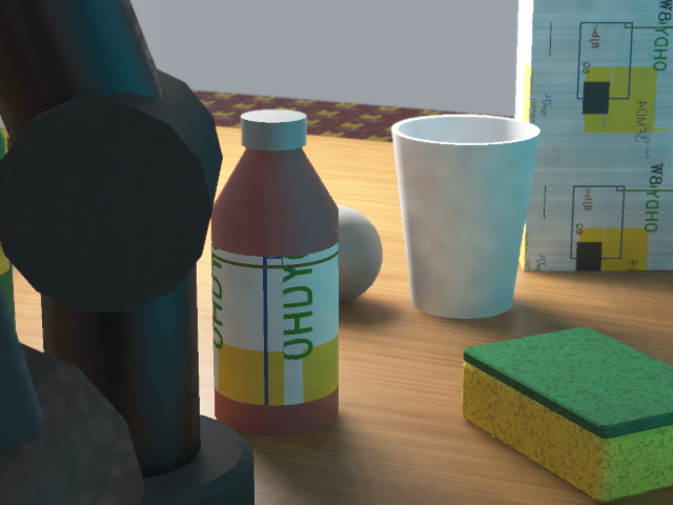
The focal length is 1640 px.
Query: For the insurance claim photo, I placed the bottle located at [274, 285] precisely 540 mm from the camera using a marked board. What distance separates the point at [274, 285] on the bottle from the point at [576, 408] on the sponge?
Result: 107 mm.
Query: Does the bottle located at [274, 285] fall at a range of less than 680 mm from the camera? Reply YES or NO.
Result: YES.
